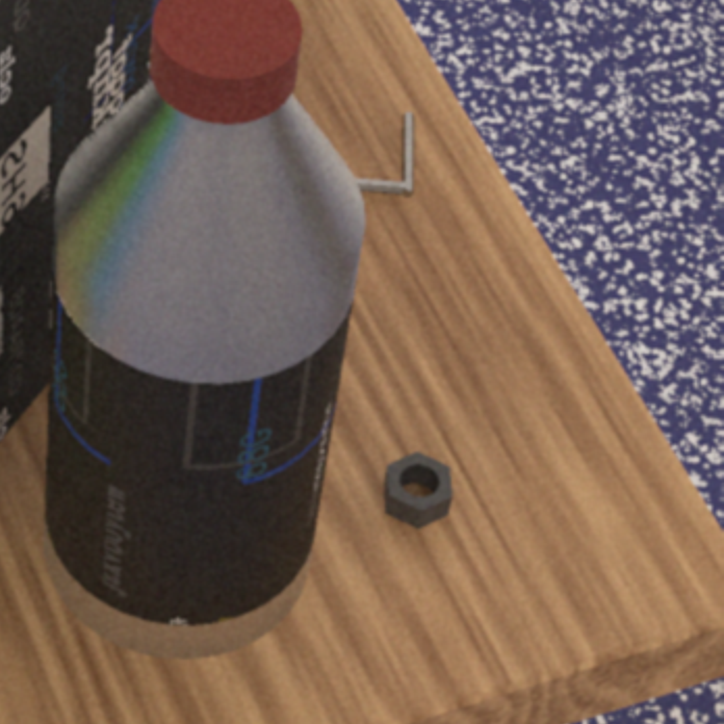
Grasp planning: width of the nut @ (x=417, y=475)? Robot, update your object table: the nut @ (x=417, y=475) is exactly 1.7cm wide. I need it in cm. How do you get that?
Physical size ≈ 1.7 cm (given)
So the width is 1.7 cm.
